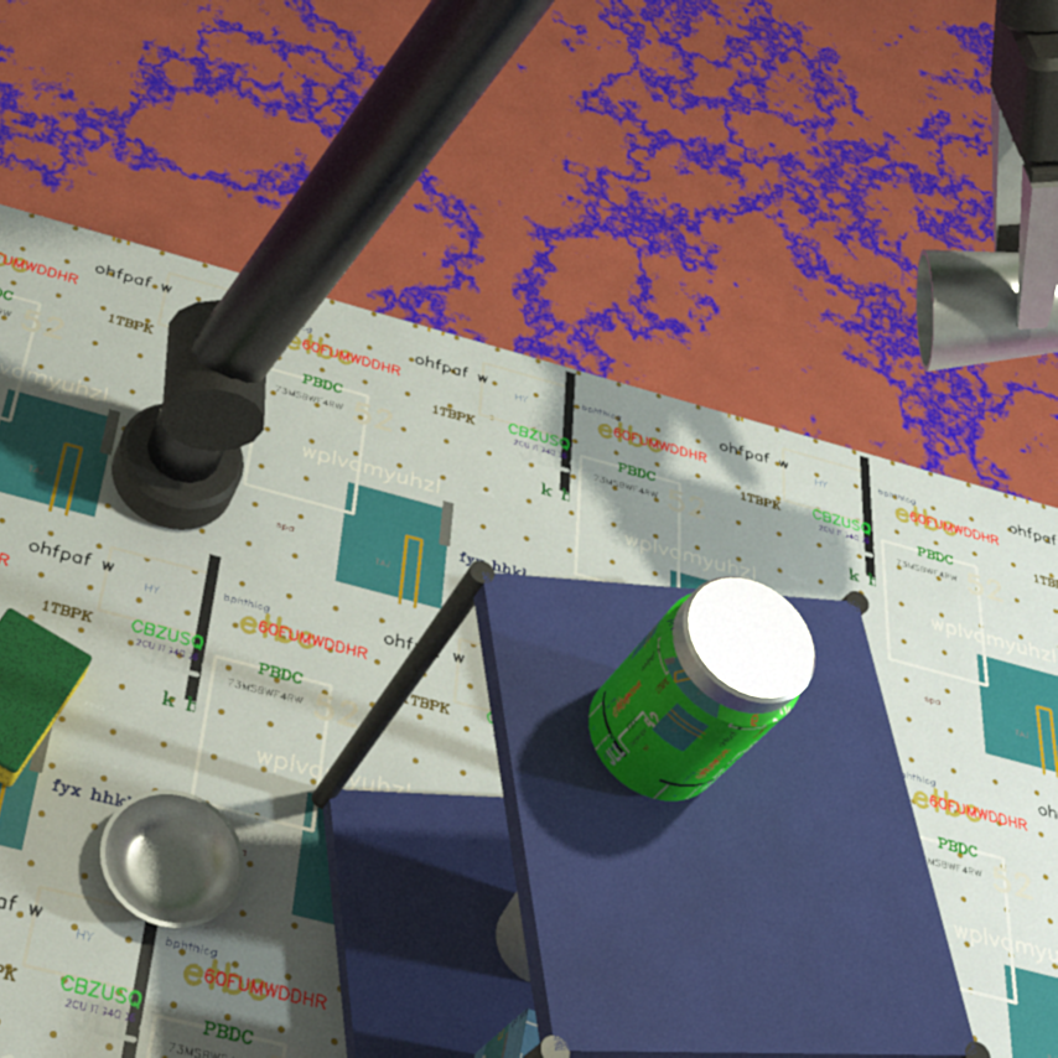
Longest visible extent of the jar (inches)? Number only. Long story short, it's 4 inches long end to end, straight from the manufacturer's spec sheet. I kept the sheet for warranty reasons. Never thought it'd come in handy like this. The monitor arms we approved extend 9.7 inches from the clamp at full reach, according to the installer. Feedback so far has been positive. 4
